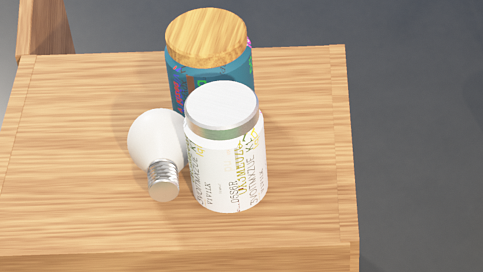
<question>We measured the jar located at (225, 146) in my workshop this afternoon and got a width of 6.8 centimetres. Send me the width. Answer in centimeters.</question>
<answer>6.8 cm</answer>
